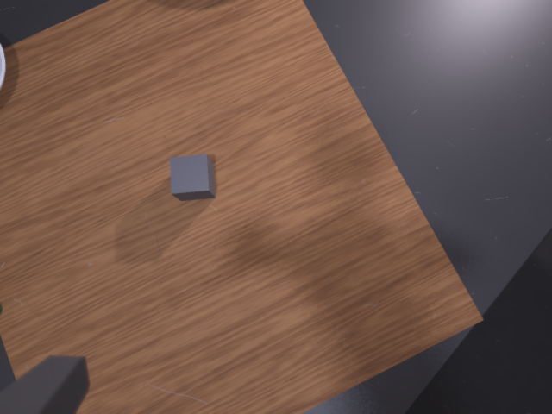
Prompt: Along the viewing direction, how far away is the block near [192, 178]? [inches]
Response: 14 in

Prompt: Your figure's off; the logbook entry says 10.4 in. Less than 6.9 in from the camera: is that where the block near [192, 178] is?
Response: no

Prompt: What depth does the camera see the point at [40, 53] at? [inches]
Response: 12.2 in

